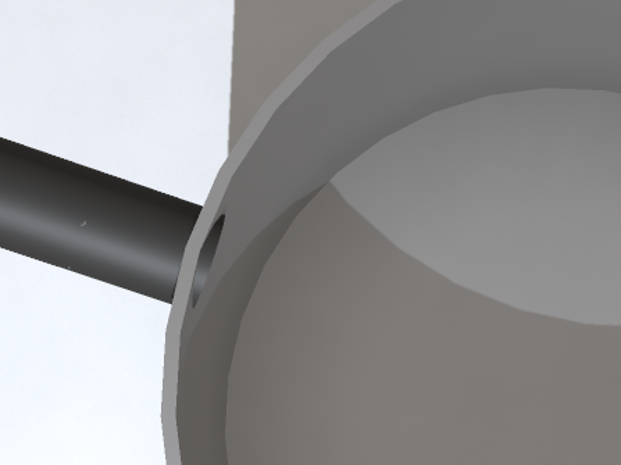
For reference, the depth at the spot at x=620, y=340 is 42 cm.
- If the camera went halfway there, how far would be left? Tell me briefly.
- Going by the figure you gave, it's 21 cm.
